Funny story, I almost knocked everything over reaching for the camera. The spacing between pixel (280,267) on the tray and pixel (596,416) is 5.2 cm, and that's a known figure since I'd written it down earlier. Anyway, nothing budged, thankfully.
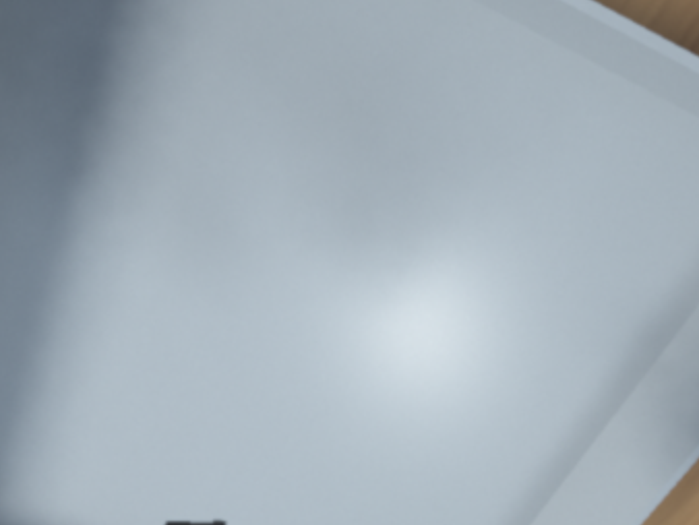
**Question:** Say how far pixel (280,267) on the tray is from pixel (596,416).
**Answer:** 5.2 cm.

